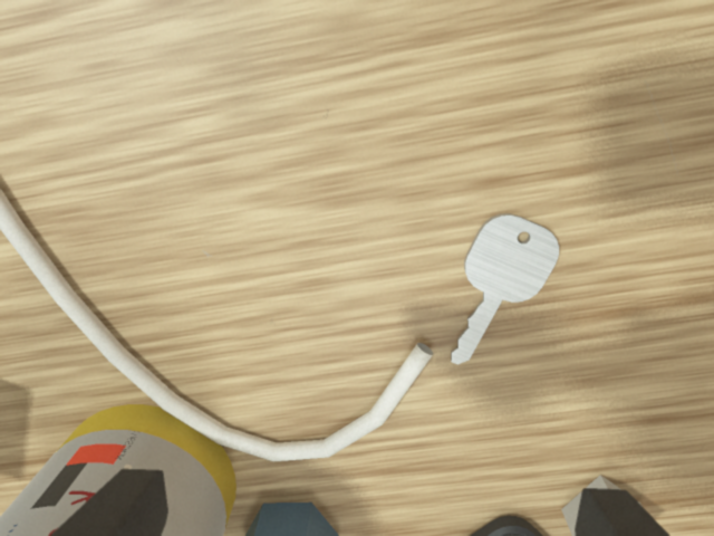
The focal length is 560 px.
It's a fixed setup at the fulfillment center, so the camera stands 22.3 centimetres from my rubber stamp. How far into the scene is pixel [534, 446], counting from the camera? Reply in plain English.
The camera is separated from pixel [534, 446] by 19.7 centimetres.
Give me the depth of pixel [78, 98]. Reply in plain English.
Pixel [78, 98] has a depth from the camera of 16.4 centimetres.
